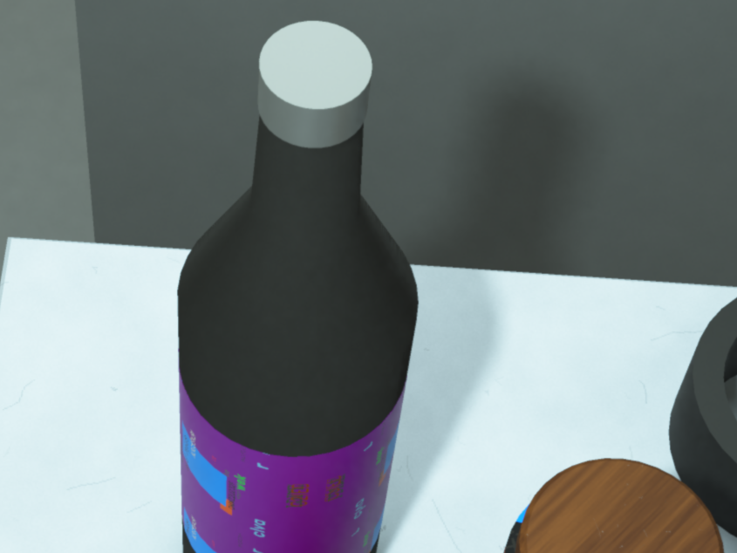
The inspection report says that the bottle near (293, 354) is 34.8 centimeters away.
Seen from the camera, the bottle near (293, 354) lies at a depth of 34.8 centimeters.
